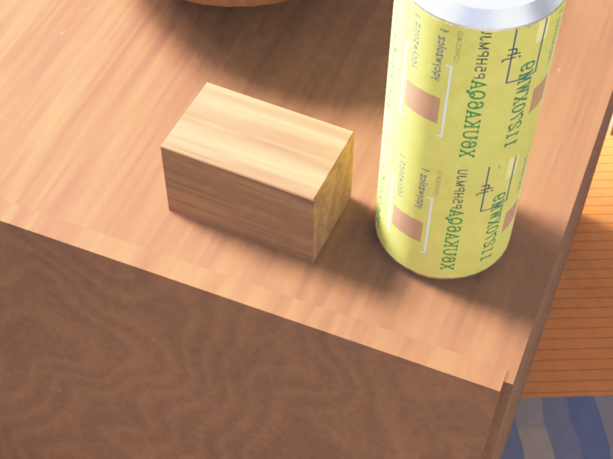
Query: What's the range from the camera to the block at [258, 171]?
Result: 16.7 inches.
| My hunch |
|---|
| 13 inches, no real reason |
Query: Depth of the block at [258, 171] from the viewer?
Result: 16.7 inches.
